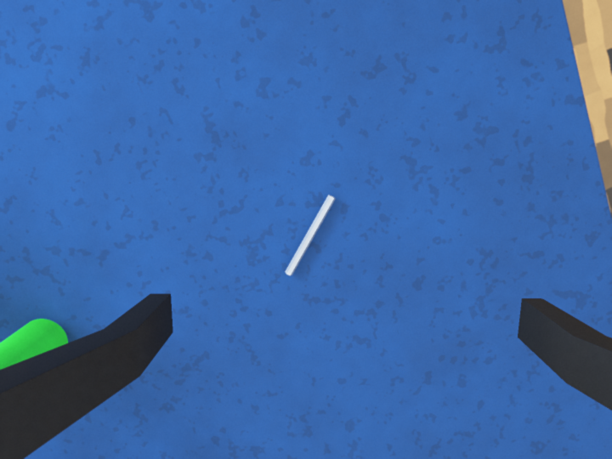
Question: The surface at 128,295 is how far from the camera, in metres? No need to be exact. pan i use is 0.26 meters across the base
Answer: 0.31 meters

